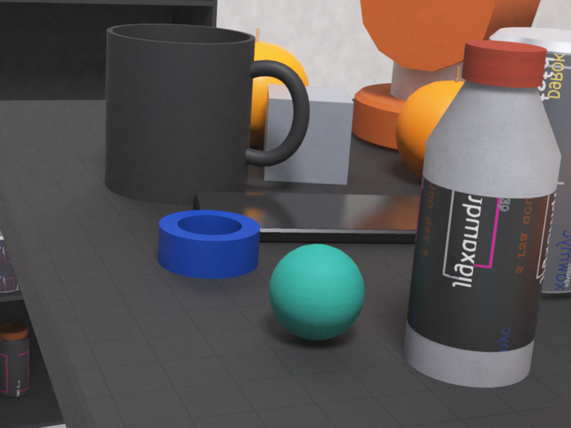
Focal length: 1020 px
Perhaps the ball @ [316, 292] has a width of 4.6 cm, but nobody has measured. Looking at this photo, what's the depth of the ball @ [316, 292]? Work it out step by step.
Physical span ≈ 3.9 cm
Edge pixels: (271, 277), (361, 307)
Span in pixels = √((361 - 271)² + (307 - 277)²) = 95 px
Distance from the camera = focal length × physical span / span in pixels = 1020 × 3.9 / 95 = 41.9 cm
